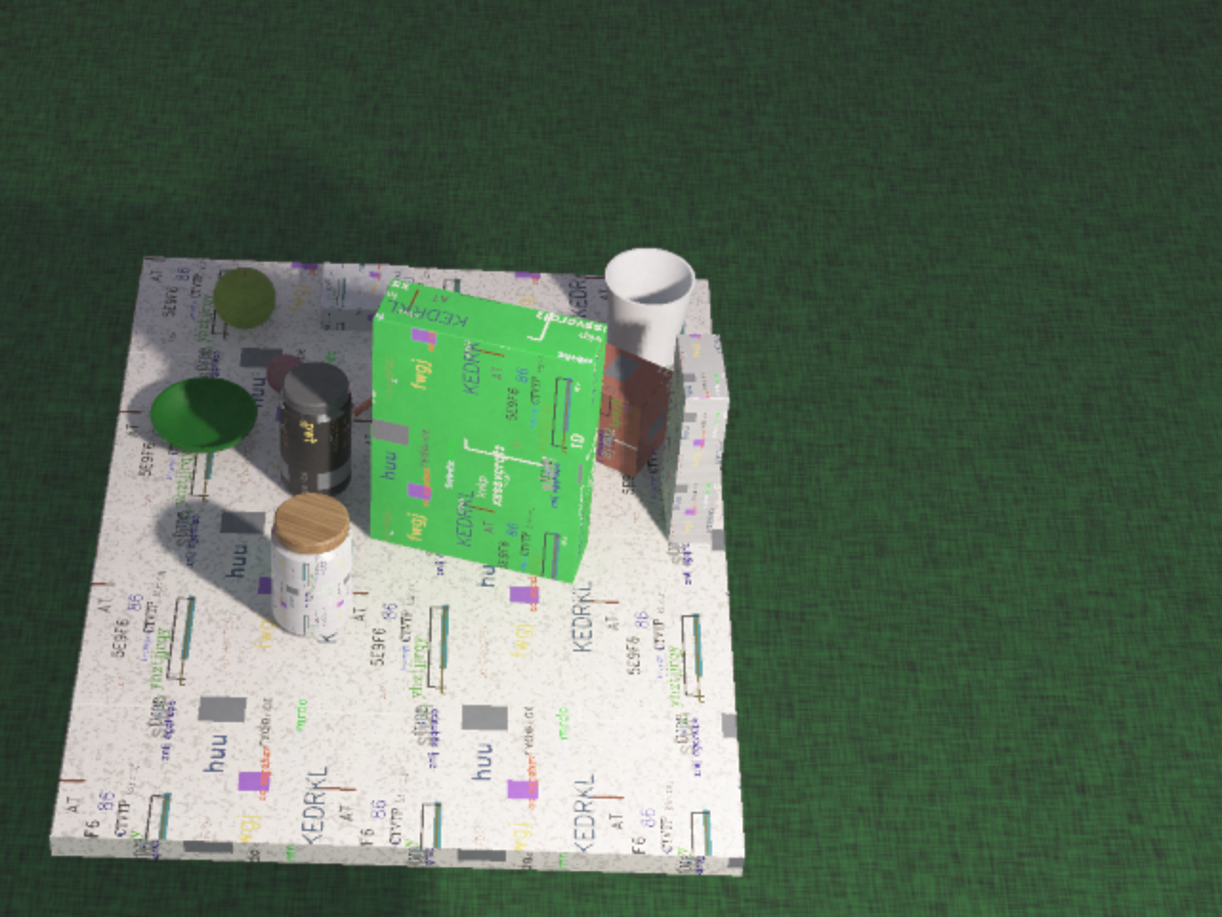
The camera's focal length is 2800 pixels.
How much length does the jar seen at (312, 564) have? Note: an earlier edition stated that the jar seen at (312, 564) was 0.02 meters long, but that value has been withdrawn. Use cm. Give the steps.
Depth ~ 252.8 cm
Endpoints: (312, 493), (312, 635)
Size in the image = 635 - 493 = 142 px
Physical size = depth * size in the image / focal length = 252.8 * 142 / 2800 = 12.8 cm
